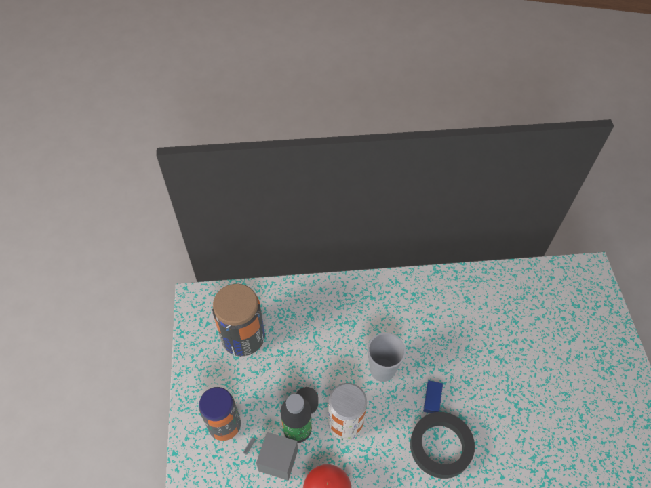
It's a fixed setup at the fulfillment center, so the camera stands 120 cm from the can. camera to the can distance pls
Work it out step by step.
Distance ≈ 120.0 cm (as stated)
Answer: 120.0 cm
